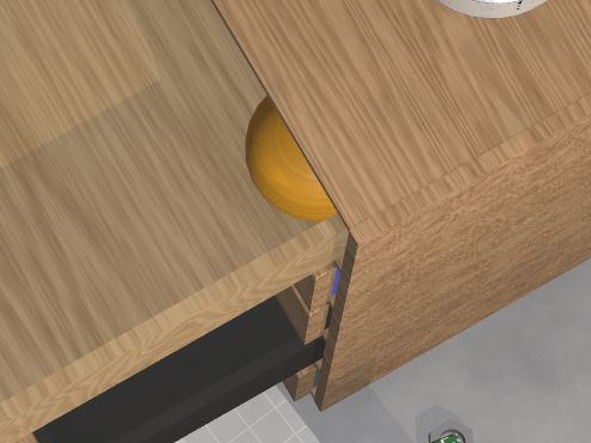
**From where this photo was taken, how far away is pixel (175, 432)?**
About 1.95 m.

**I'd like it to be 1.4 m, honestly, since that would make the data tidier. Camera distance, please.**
About 1.95 m.

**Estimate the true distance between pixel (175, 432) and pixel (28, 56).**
About 0.31 m.

